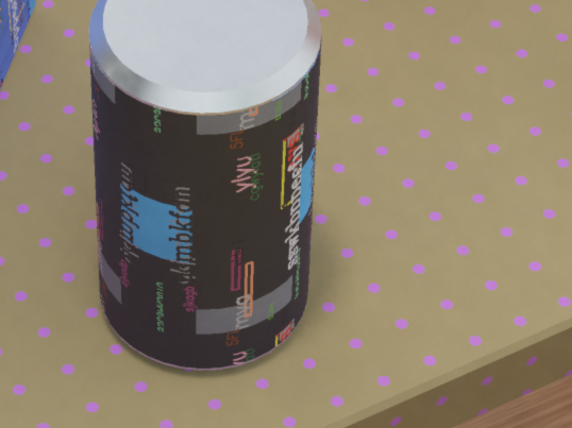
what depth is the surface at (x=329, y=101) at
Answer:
85.7 cm
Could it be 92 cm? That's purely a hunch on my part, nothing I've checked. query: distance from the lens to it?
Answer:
85.7 cm
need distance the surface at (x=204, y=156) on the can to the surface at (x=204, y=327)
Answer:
7.6 cm
